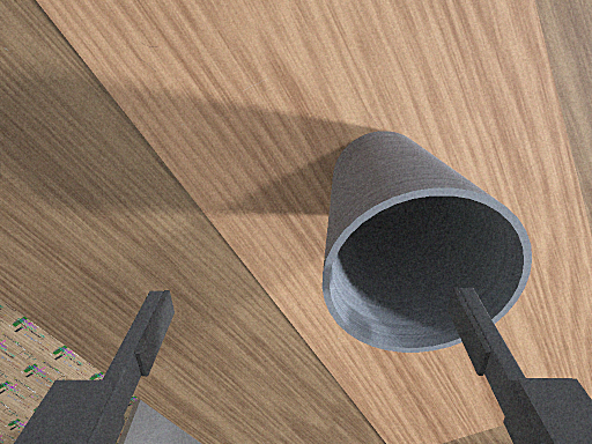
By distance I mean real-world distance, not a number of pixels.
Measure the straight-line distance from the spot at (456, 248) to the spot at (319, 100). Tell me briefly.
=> Close to 4.3 inches.
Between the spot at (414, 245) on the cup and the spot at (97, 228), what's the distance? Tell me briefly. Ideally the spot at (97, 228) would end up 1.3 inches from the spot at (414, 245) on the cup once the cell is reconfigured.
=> Estimated: 8.1 inches.
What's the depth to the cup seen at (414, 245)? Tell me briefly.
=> The depth is 8.9 inches.
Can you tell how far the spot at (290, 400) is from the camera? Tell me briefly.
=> The spot at (290, 400) sits about 14.2 inches away.
